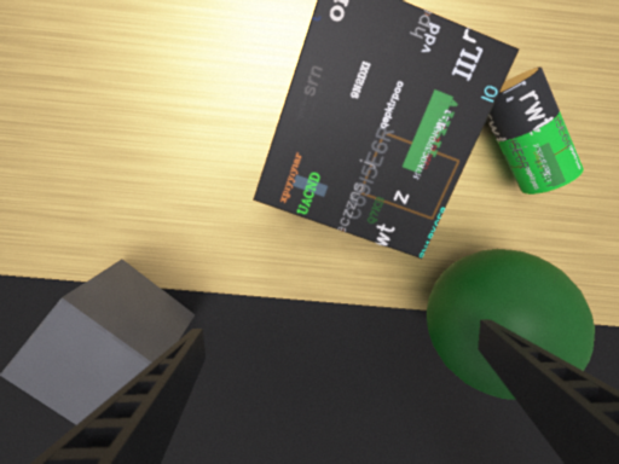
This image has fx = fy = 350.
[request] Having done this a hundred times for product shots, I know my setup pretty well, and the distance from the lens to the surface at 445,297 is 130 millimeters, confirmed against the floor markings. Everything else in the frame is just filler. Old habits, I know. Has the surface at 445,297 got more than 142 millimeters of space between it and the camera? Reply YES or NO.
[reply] NO
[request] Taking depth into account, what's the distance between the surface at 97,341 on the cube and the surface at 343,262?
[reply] About 101 millimeters
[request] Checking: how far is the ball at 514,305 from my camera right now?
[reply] About 113 millimeters
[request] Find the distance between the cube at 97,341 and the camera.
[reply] About 124 millimeters
